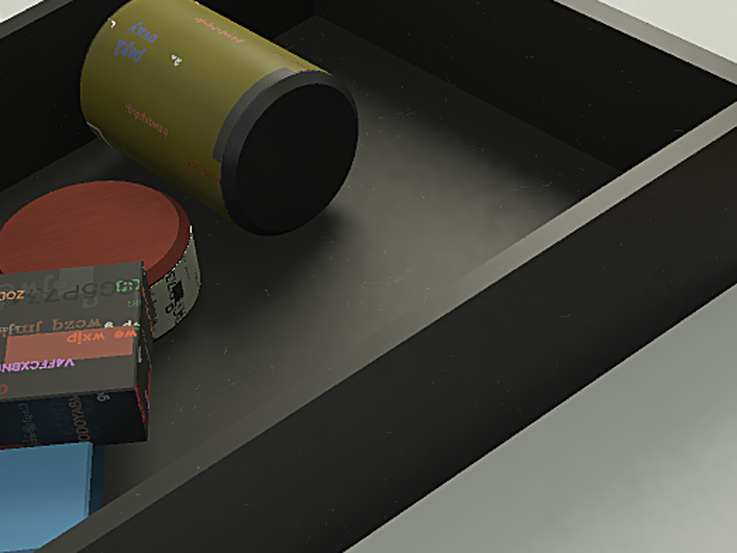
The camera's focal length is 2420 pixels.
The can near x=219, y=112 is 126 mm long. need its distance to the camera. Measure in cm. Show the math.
True span ~ 12.6 cm (given)
Opposite edges: (98, 33), (342, 186)
Span in pixels = sqrt((342 - 98)**2 + (186 - 33)**2) = 288 px
Depth = focal length * true span / span in pixels = 2420 * 12.6 / 288 = 105.9 cm
